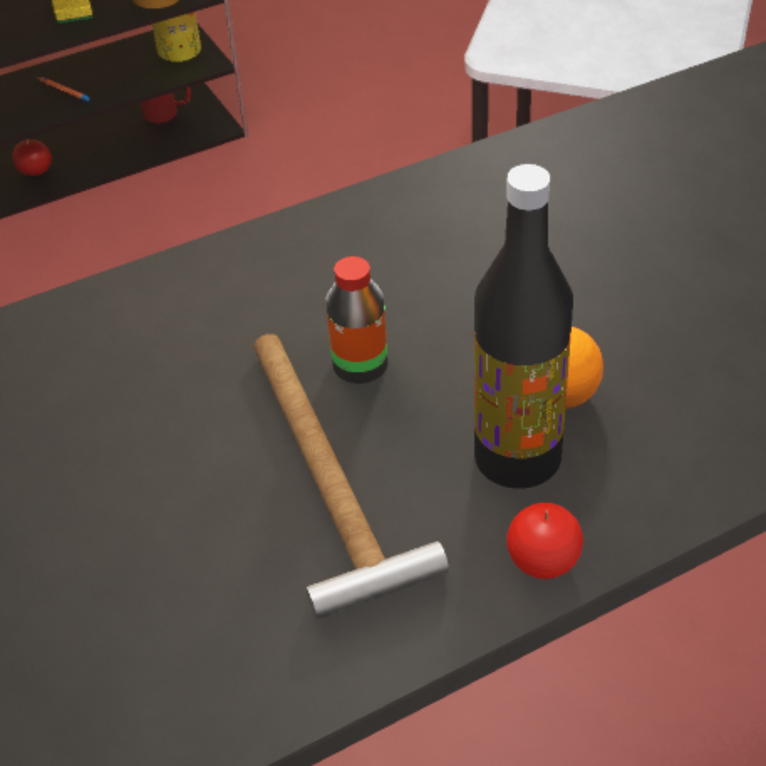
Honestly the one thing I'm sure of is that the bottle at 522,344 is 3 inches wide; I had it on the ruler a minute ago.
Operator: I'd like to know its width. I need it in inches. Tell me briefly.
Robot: 3 inches, as you mentioned.
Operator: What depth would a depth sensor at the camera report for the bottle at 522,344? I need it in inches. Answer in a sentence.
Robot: That's 42 inches.
